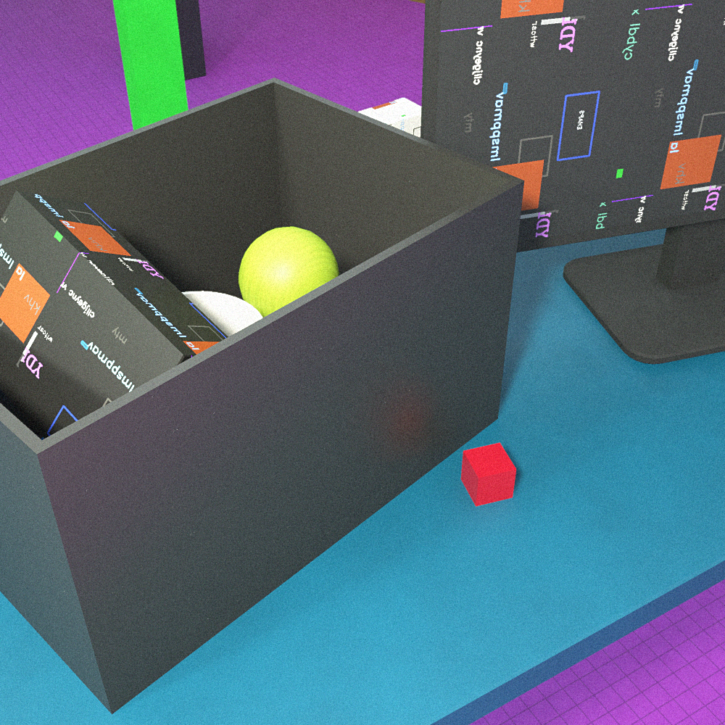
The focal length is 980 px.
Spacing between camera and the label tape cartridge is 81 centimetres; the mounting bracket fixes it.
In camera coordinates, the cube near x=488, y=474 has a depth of 72 centimetres.
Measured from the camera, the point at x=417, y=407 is 71 centimetres away.
